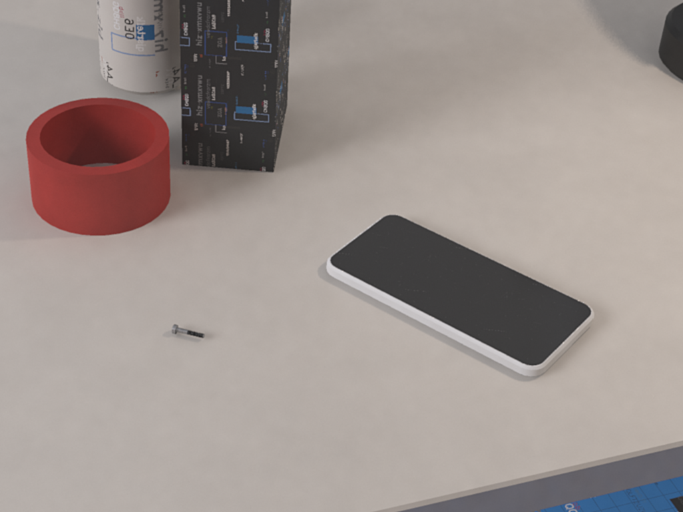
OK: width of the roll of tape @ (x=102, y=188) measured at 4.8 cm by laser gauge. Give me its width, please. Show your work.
Physical size = 4.8 cm (as stated)
There's nothing to calculate: the width is 4.8 cm.
